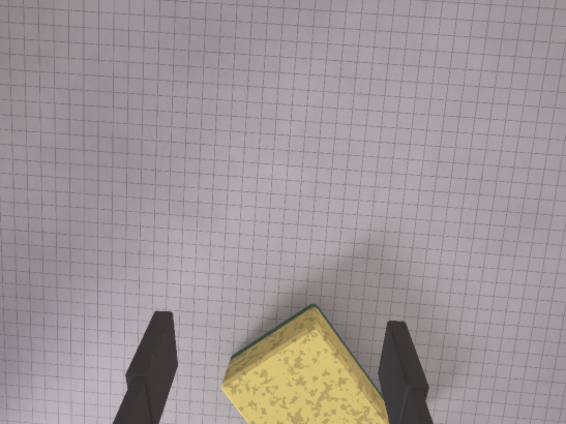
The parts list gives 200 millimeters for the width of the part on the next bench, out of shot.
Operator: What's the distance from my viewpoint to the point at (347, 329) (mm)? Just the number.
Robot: 271
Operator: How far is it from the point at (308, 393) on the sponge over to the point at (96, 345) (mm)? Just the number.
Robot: 147
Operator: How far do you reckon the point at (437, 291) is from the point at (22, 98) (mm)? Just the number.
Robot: 288
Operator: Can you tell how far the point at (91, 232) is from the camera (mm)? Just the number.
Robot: 268
